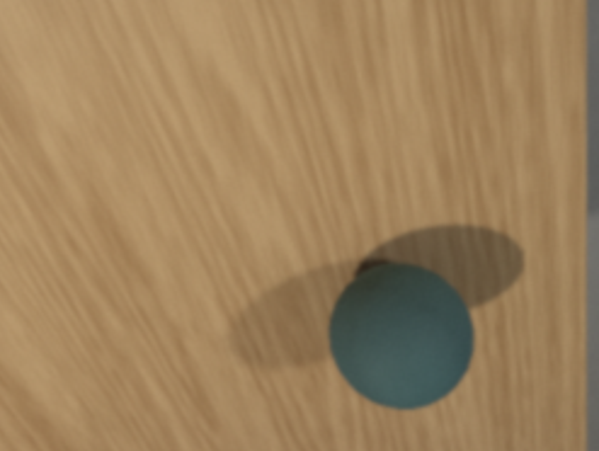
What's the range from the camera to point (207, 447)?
Roughly 53.3 cm.
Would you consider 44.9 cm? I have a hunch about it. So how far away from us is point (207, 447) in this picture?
Roughly 53.3 cm.
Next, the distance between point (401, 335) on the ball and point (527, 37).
Roughly 13.5 cm.
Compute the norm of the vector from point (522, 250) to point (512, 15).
Roughly 13.6 cm.
